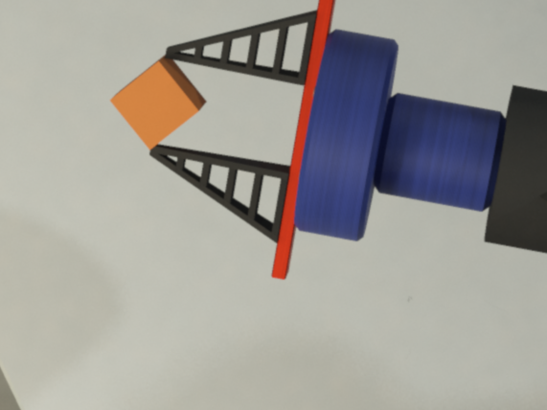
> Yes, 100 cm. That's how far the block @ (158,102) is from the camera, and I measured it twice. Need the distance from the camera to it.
100 cm
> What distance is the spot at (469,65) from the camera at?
Around 133.2 cm
